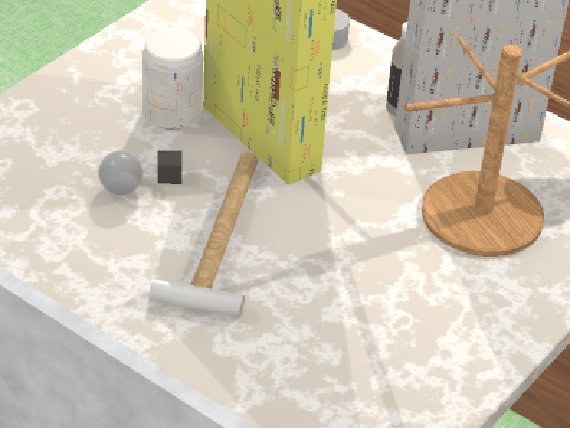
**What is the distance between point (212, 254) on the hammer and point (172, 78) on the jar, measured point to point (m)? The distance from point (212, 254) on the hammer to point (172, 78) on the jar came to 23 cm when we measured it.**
0.23

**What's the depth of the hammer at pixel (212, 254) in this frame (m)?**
1.59

